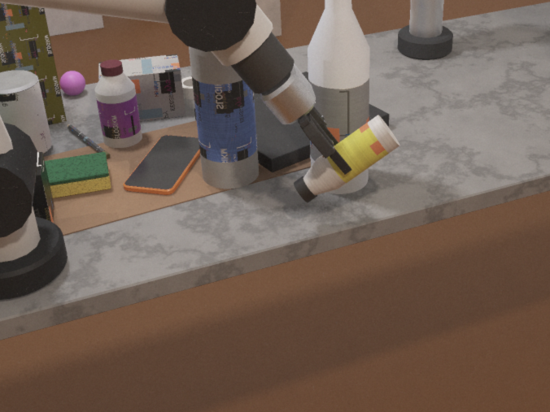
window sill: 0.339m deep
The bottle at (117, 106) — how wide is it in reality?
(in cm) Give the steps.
Depth ≈ 114.2 cm
Edge pixels: (98, 106), (136, 100)
Size in the image = √((136 - 98)² + (106 - 100)²) = 38 px
Focal length ≈ 810 px
Actual size = depth × size in the image / focal length = 114.2 × 38 / 810 = 5.4 cm
